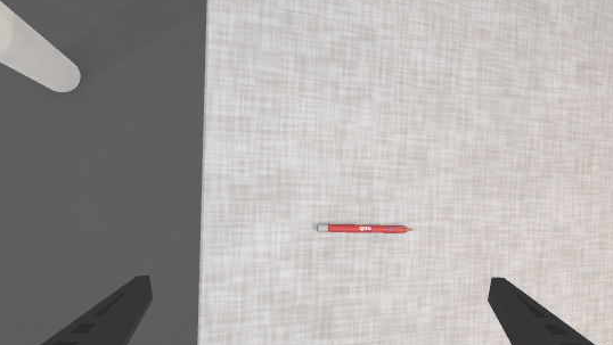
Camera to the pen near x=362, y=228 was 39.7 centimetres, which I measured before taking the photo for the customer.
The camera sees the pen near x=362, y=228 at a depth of 39.7 centimetres.
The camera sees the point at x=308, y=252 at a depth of 39 centimetres.
